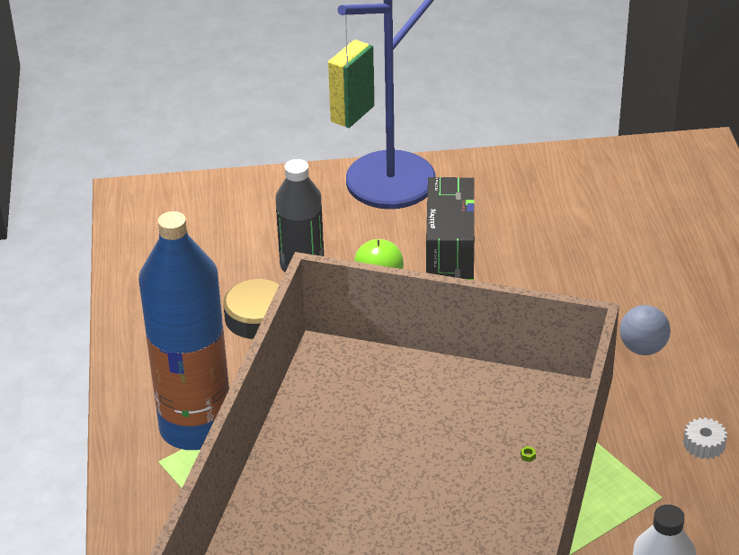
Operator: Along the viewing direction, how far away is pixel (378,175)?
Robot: 2.46 metres
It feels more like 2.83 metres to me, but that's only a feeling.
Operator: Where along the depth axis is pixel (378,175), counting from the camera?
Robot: 2.46 metres
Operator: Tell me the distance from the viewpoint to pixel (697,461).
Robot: 2.06 metres
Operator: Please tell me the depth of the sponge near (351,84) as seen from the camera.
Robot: 2.28 metres
